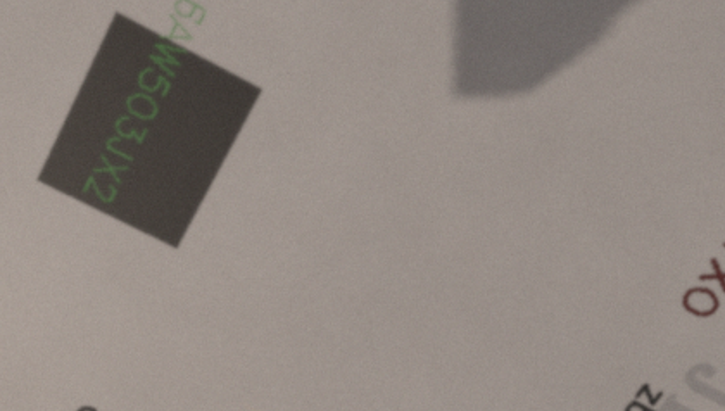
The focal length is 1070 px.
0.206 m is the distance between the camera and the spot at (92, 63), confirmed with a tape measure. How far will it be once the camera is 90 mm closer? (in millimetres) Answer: 116 mm
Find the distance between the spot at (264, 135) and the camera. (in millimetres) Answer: 211 mm
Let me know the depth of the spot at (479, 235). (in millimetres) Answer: 218 mm
